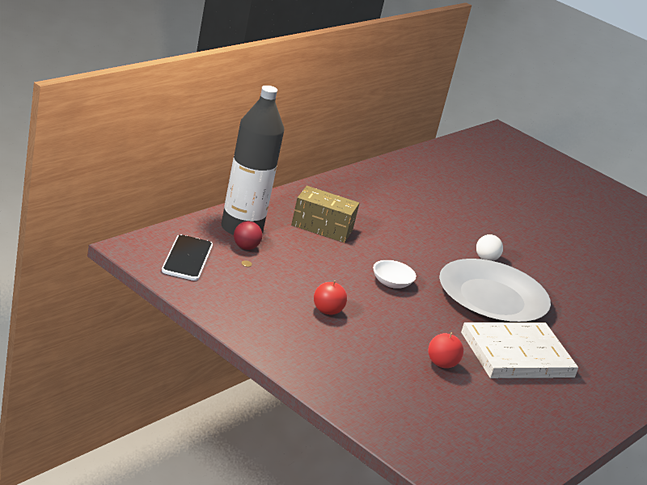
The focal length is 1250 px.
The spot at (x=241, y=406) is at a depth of 3.31 m.
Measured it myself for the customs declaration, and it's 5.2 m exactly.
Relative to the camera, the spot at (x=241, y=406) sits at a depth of 5.2 m.
